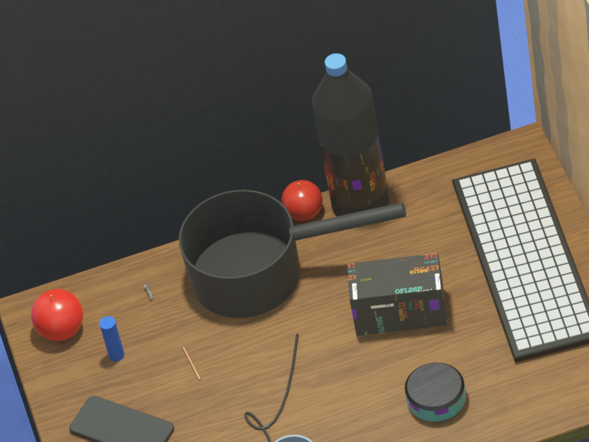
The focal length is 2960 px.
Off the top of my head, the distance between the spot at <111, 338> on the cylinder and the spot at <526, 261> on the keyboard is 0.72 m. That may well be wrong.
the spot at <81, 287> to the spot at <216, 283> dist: 0.25 m
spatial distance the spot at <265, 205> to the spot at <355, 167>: 0.15 m
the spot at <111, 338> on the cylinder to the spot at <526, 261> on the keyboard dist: 0.62 m
